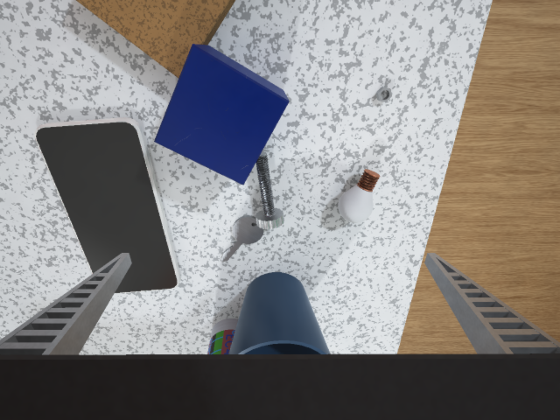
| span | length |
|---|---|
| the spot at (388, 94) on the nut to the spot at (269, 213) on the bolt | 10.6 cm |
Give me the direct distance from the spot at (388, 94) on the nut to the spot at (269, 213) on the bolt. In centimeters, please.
10.6
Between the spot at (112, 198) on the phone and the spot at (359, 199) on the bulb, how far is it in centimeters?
16.3
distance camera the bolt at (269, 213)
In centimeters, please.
21.2
